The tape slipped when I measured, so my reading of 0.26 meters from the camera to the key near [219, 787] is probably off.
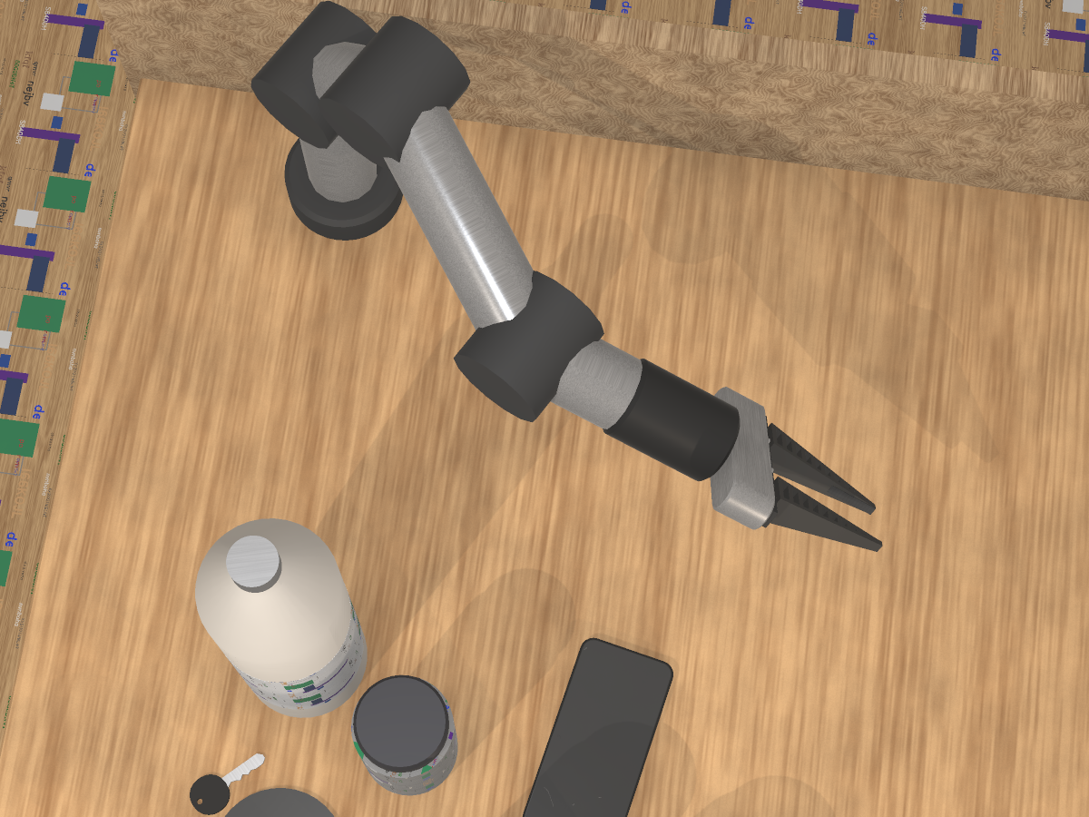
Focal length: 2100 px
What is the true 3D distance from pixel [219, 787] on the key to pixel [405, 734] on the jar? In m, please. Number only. 0.19
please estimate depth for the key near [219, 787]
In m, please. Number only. 1.46
